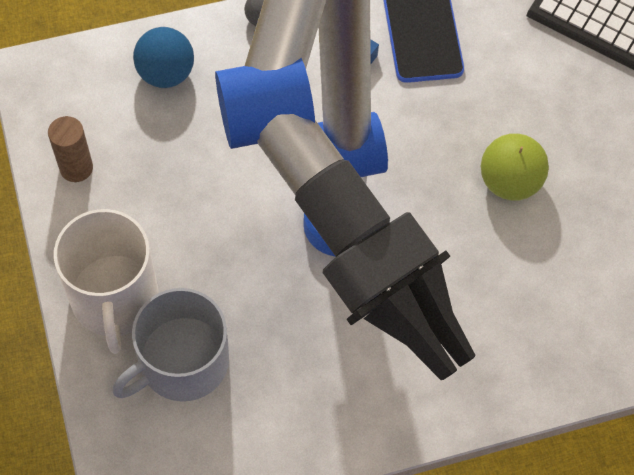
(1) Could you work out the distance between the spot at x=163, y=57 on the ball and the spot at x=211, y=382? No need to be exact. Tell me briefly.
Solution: roughly 0.4 metres
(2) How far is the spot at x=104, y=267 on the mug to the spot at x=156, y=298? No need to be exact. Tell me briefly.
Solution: It comes to 0.1 metres.
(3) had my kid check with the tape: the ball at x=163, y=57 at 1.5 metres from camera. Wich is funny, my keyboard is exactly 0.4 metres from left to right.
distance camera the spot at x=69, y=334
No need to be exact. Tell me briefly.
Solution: 1.4 metres.
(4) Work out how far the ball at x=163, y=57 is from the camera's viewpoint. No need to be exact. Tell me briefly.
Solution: Depth: 1.5 metres.
